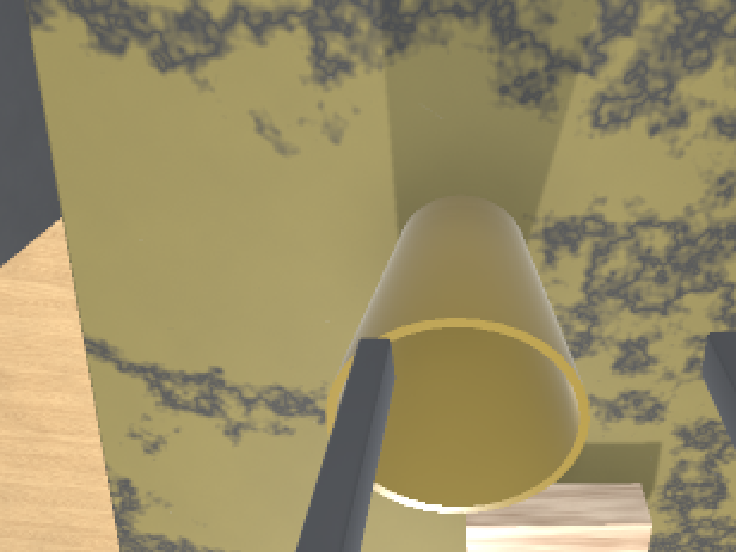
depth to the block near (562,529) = 32.2 centimetres.
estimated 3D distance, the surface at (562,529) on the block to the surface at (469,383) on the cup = 13 centimetres.
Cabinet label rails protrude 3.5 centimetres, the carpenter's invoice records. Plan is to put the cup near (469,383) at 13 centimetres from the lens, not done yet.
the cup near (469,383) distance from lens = 24.6 centimetres.
